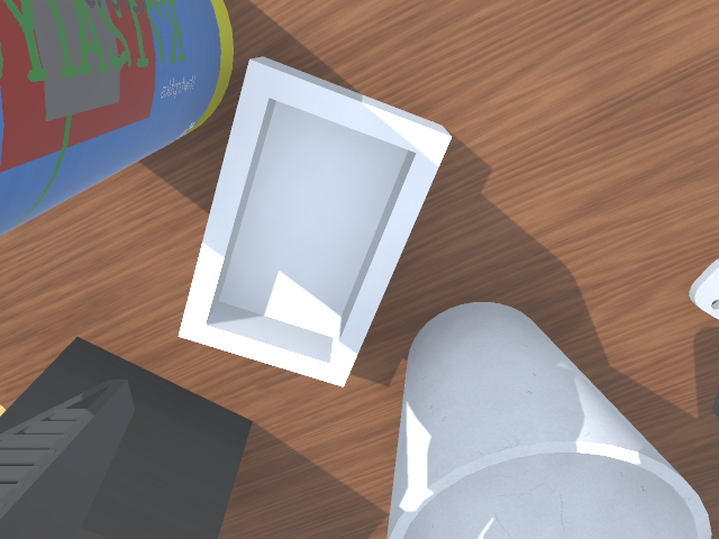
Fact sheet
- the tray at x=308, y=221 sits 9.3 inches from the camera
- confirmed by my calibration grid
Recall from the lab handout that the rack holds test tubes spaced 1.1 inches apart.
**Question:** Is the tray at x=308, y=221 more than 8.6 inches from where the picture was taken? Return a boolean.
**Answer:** True

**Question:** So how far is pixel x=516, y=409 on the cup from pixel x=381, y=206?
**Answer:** 4.2 inches.

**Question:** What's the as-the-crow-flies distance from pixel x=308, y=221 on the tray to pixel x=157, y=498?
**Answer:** 5.3 inches.

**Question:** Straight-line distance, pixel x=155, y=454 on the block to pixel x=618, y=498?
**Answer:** 7.8 inches.

